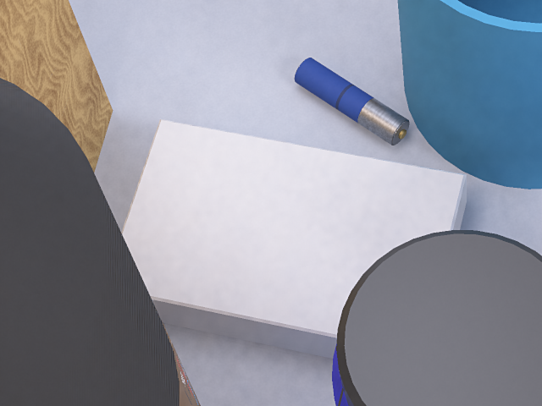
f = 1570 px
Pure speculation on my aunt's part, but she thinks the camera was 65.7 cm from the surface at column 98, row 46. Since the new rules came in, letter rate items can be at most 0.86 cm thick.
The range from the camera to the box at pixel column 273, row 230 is 51.3 cm.
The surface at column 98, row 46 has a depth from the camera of 57.9 cm.
